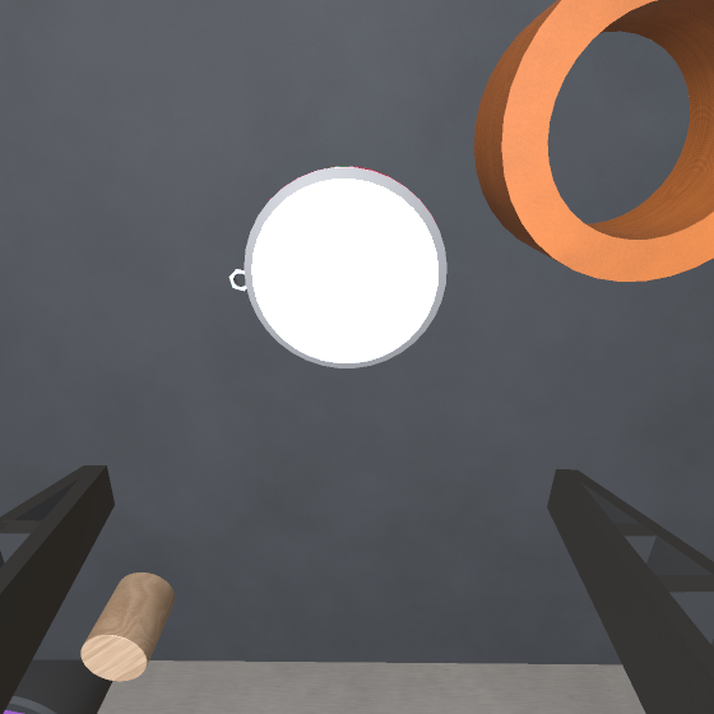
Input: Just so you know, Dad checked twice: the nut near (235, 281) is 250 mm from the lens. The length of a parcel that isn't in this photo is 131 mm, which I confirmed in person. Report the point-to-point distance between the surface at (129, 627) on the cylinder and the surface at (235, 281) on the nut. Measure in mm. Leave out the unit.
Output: 211
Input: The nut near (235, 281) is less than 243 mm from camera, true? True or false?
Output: False
